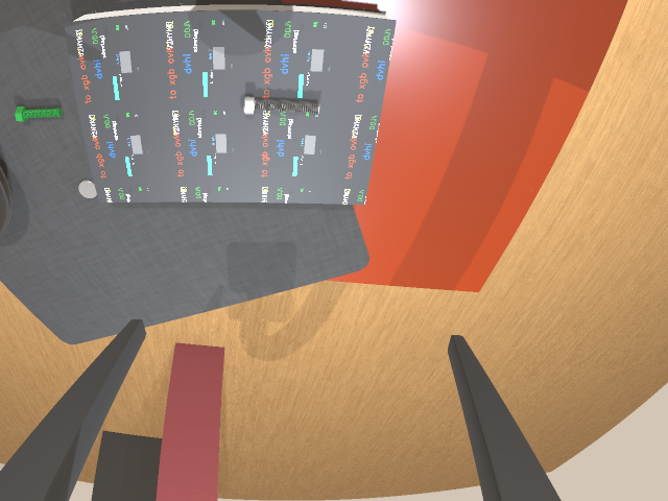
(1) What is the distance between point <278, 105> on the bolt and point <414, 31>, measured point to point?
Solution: 12.2 centimeters
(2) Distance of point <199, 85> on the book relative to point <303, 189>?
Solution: 11.8 centimeters
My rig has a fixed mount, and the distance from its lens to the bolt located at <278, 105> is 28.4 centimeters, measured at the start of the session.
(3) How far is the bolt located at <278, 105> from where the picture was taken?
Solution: 28.4 centimeters
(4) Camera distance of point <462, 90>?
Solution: 33.2 centimeters
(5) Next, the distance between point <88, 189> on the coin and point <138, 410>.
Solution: 256.2 centimeters
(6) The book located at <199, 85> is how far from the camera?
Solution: 27.4 centimeters
